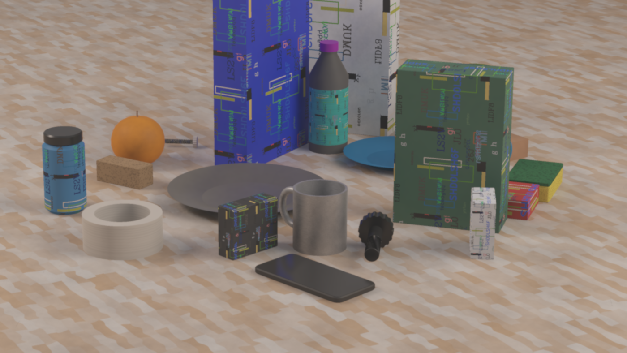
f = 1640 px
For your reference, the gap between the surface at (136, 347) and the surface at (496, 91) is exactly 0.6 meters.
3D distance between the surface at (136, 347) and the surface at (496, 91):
0.6 meters.
